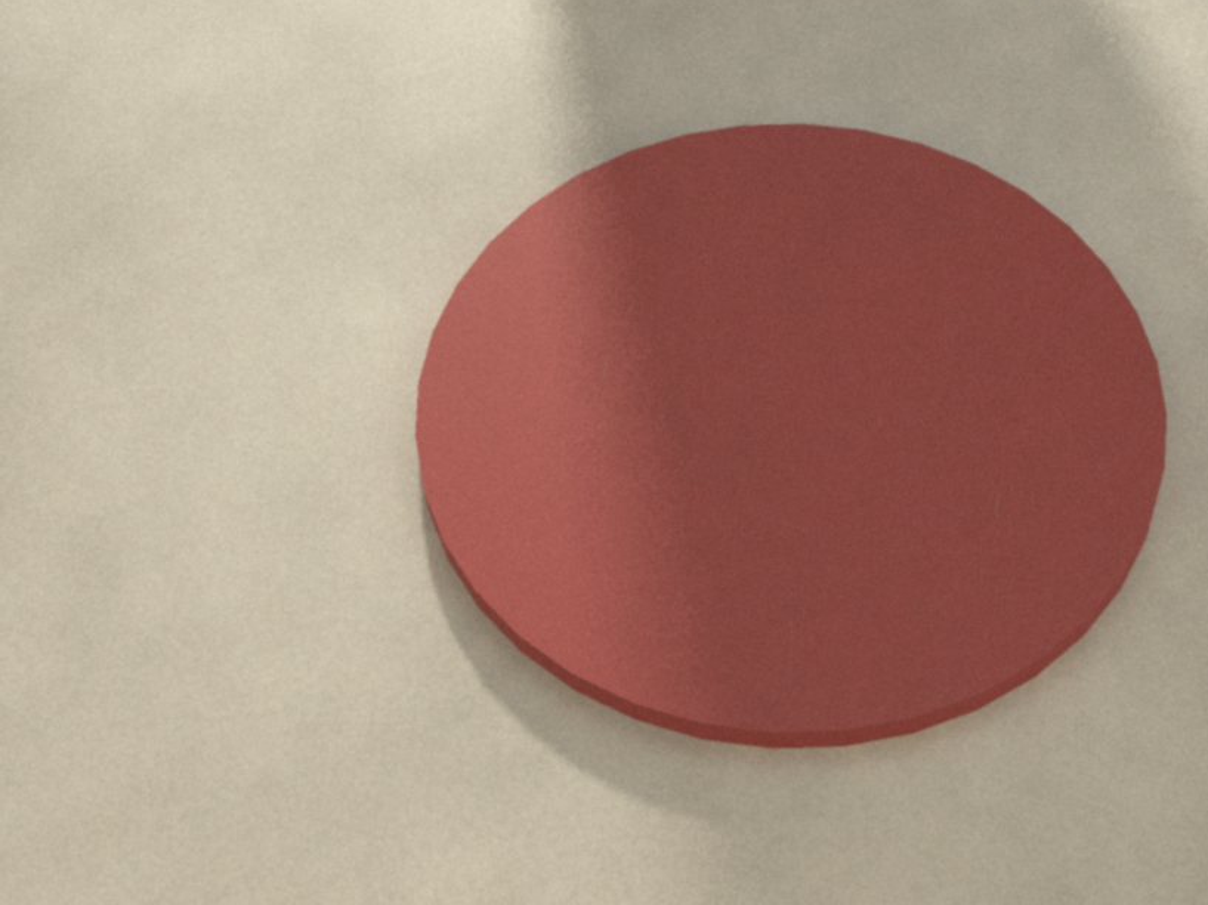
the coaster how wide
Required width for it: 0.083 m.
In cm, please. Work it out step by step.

Depth ≈ 29.1 cm
Endpoints: (416, 435), (1165, 435)
Apparent size = 1165 - 416 = 749 px
Focal length ≈ 2310 px
True size = depth * apparent size / focal length = 29.1 * 749 / 2310 = 9.4 cm
